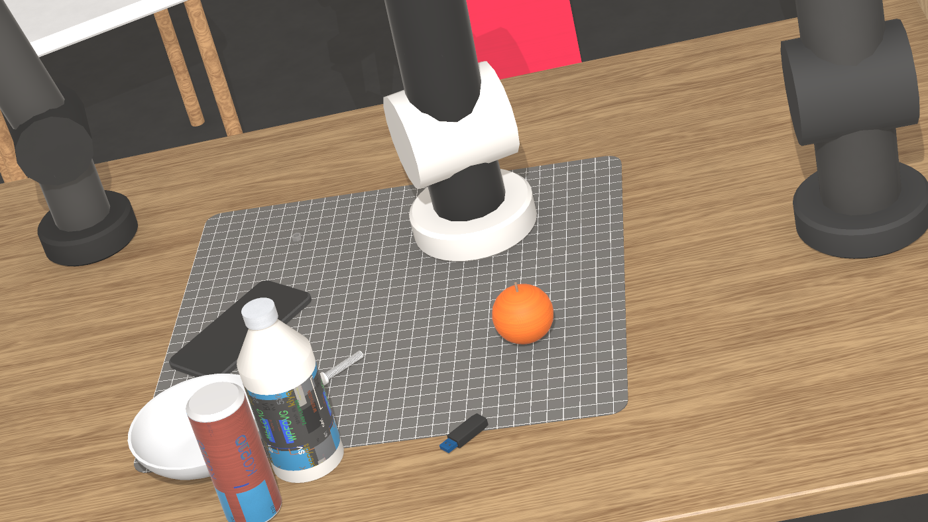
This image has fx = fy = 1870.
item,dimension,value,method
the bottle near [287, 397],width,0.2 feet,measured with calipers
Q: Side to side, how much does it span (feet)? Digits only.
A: 0.2
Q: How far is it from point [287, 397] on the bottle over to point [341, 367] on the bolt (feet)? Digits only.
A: 0.5
